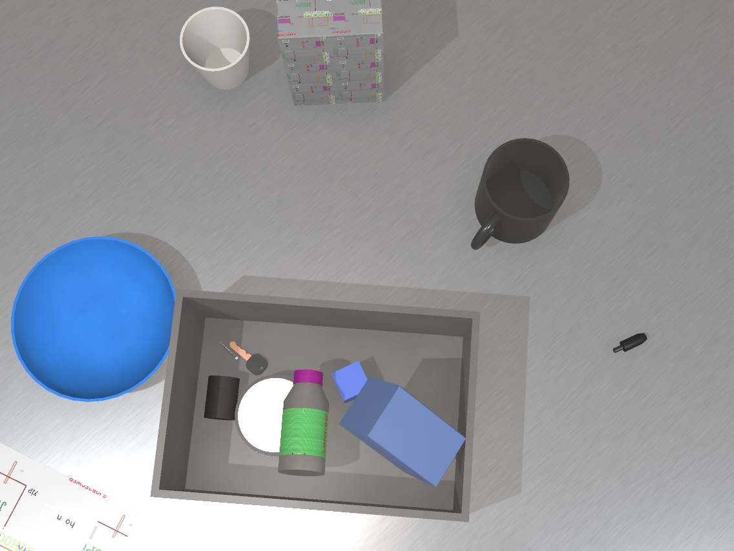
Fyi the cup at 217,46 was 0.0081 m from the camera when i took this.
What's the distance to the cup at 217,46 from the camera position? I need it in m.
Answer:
That 0.0081 m doesn't fit this picture. I'd estimate 1.102 m.
